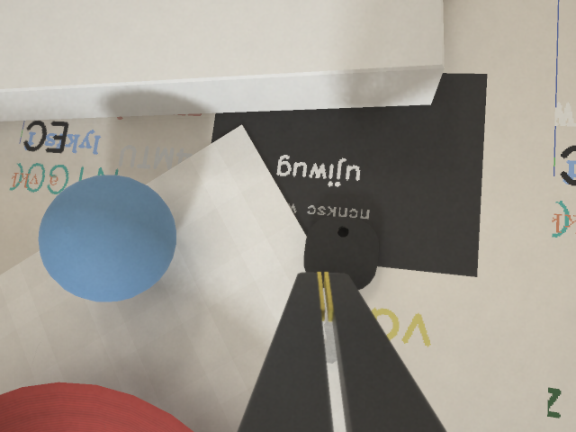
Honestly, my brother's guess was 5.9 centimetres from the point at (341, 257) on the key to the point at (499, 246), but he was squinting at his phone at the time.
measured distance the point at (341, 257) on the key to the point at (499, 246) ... 5.3 centimetres.
